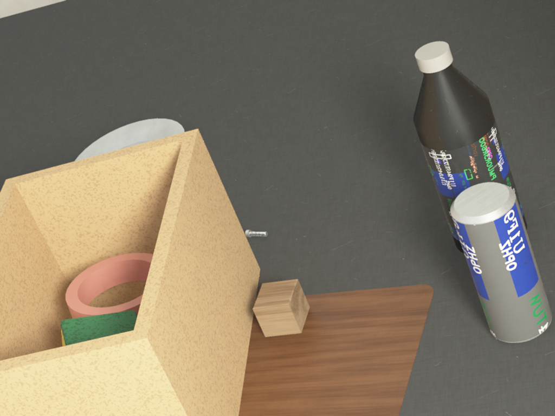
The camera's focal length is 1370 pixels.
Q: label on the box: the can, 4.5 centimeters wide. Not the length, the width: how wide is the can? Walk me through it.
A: True size = 4.5 cm (as stated)
So the width is 4.5 cm.
